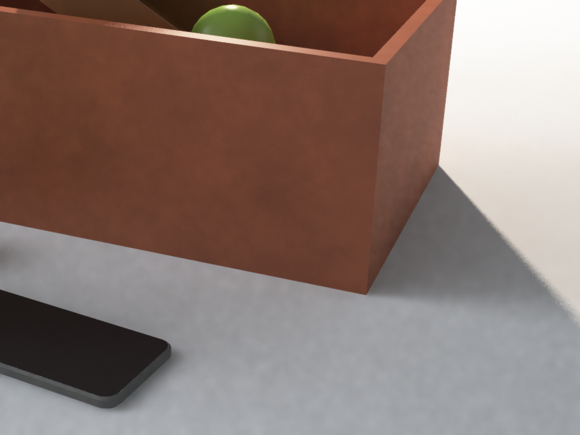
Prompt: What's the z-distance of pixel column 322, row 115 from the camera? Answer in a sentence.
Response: The range from the camera to pixel column 322, row 115 is 69.9 cm.

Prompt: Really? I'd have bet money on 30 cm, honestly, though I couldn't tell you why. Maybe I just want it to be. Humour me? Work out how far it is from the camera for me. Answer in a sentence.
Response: Measured from the camera, pixel column 322, row 115 is 69.9 cm away.

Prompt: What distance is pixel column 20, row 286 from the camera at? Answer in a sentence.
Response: Along the camera's viewing axis, pixel column 20, row 286 is 73.5 cm out.

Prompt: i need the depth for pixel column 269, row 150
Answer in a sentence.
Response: Pixel column 269, row 150 has a depth from the camera of 72.2 cm.

